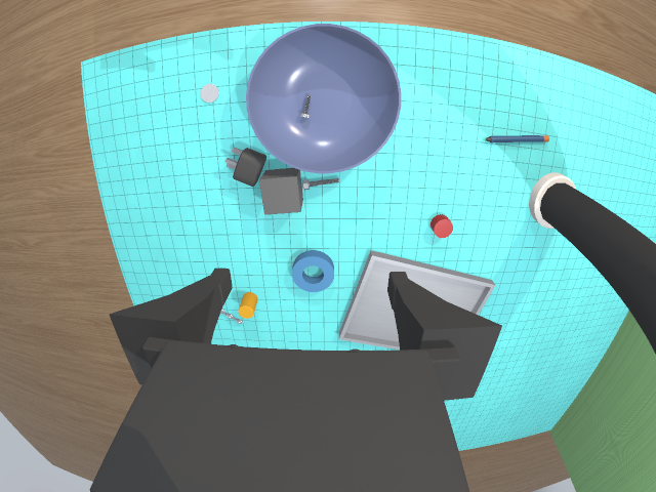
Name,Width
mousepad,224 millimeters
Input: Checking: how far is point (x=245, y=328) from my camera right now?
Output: Estimated at 564 millimeters.
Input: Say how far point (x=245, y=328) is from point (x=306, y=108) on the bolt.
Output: Somewhere around 385 millimeters.
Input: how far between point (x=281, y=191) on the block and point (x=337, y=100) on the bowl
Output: Approximately 135 millimeters.
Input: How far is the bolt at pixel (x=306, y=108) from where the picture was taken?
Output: 383 millimeters, roughly.
